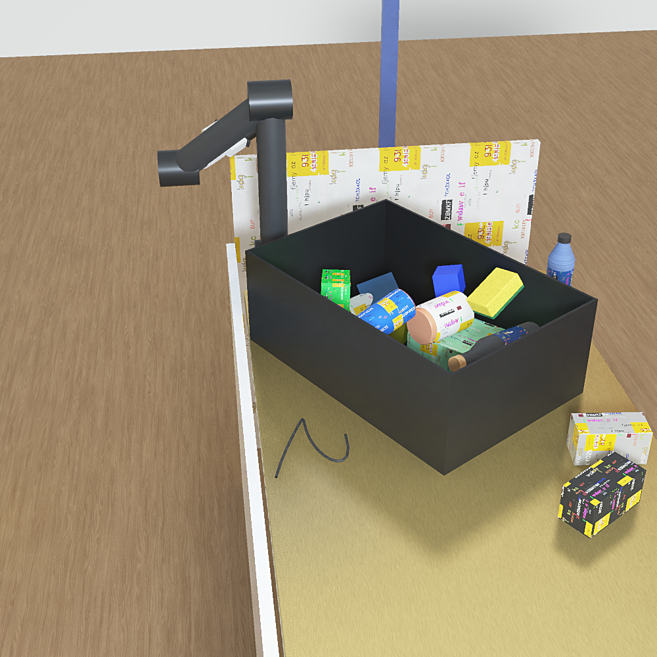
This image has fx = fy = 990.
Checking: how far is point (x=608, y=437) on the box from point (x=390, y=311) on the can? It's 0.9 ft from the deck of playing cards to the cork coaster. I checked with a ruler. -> 1.5 ft
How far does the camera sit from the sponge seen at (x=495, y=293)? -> 6.4 ft
